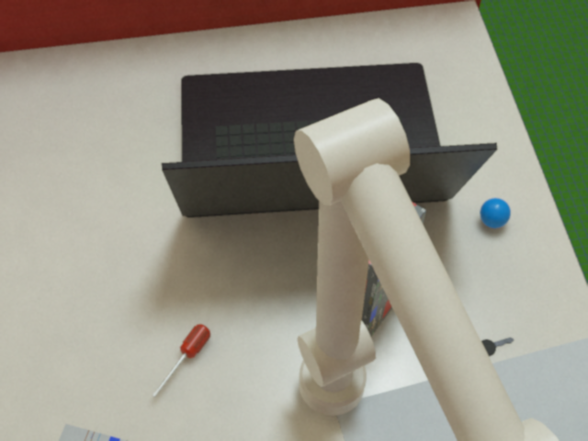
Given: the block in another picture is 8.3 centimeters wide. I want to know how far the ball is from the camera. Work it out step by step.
Actual span: about 3.8 cm
Opposite edges: (480, 212), (510, 212)
Span in the image = 510 - 480 = 30 px
Focal length: about 820 px
Depth = focal length * actual span / span in the image = 820 * 3.8 / 30 = 103.9 cm
